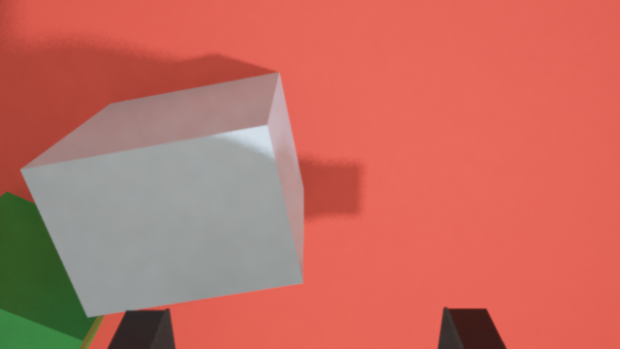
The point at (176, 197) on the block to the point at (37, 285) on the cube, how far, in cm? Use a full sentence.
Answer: From the point at (176, 197) on the block to the point at (37, 285) on the cube it is 7.2 cm.
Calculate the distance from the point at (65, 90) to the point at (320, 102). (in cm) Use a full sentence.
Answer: As the crow flies, the point at (65, 90) to the point at (320, 102) is 9 cm.
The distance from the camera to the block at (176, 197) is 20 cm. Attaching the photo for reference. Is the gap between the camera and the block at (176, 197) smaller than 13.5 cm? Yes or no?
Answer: No.
